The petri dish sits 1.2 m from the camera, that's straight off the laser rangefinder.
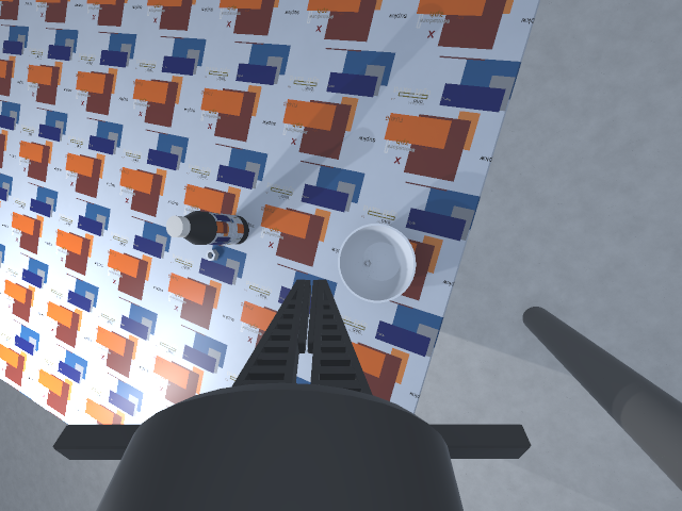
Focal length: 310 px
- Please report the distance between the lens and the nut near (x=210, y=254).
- 0.563 m.
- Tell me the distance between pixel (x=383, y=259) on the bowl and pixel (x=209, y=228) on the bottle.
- 0.26 m.
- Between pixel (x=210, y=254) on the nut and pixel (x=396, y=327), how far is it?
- 0.357 m.
